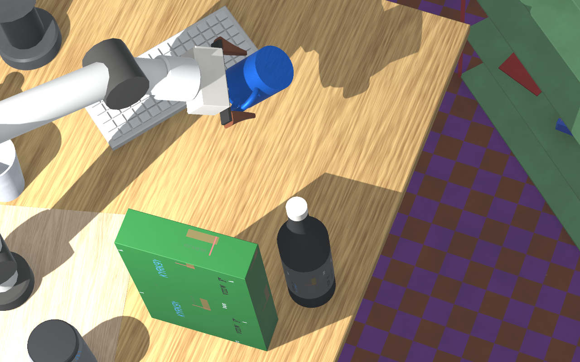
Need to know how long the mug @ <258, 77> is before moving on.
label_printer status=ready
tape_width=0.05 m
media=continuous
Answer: approx. 0.11 m
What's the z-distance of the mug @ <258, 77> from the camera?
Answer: approx. 2.13 m
